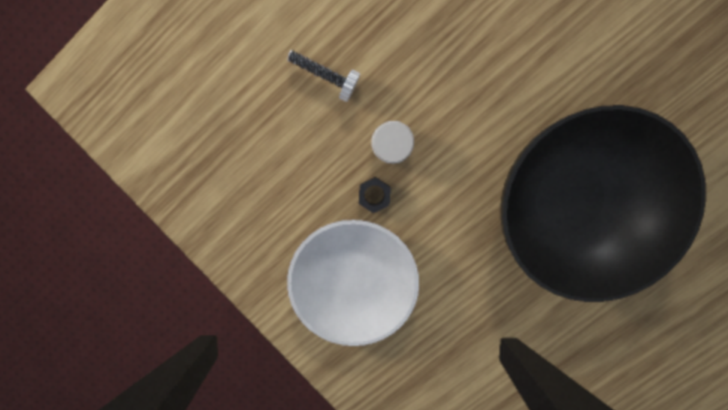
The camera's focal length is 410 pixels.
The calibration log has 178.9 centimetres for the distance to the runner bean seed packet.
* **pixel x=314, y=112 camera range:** 33.7 centimetres
